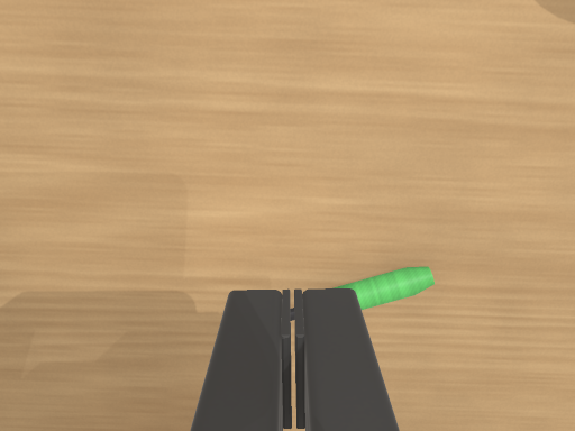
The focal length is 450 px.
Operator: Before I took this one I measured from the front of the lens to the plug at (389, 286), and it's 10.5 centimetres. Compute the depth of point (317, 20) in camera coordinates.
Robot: 9.5 centimetres from the camera.
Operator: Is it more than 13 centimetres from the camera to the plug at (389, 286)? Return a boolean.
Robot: false
